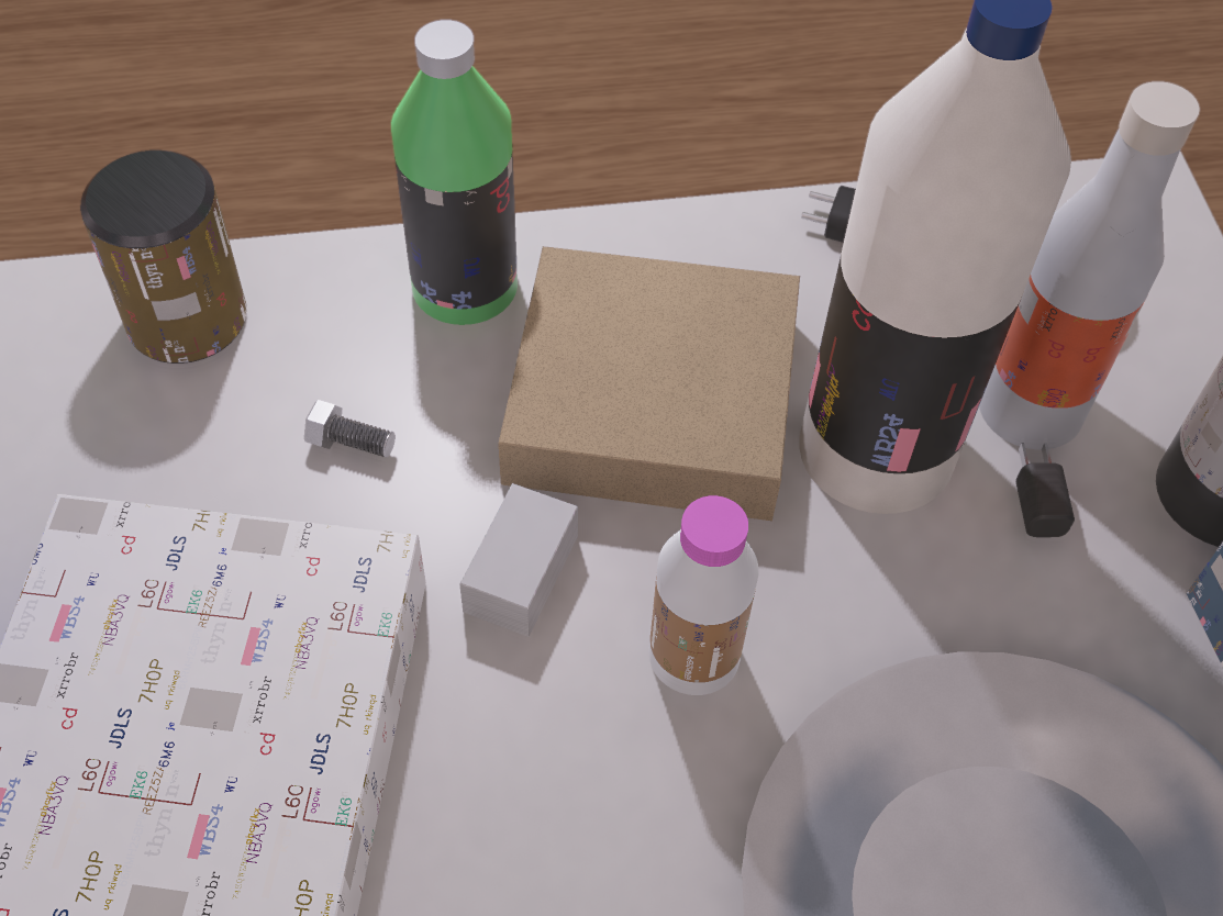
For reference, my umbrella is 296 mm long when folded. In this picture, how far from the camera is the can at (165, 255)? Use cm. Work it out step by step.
True size ≈ 7.2 cm
Edge pixels: (103, 273), (229, 239)
Apparent size = √((229 − 103)² + (273 − 239)²) = 131 px
Focal length ≈ 1490 px
Depth = focal length × true size ÷ apparent size = 1490 × 7.2 ÷ 131 = 81.9 cm
